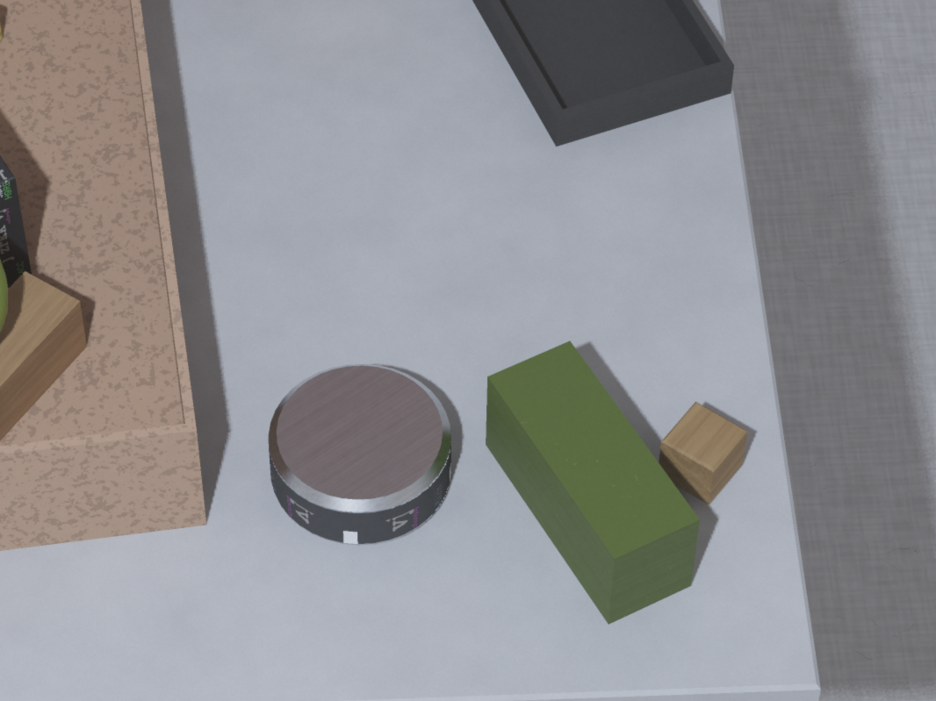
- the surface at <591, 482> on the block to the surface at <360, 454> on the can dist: 0.4ft.
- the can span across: 0.3ft.
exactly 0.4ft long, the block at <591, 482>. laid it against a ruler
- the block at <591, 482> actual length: 0.4ft.
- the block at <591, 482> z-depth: 4.1ft.
